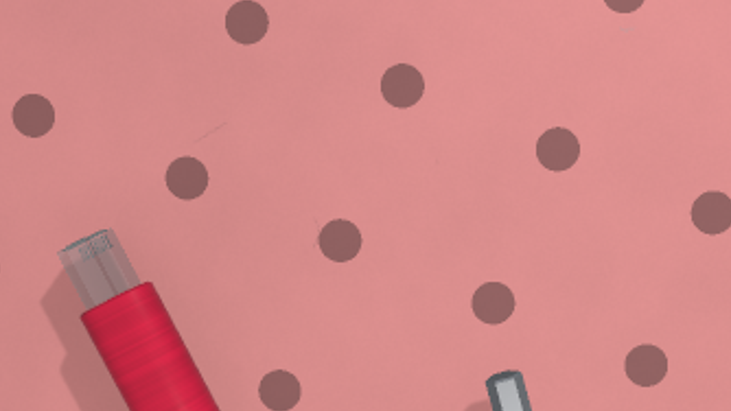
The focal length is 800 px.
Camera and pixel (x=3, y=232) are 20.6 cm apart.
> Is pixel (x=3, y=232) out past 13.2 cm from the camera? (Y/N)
Y
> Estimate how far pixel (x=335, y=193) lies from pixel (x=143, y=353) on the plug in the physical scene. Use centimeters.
5.9
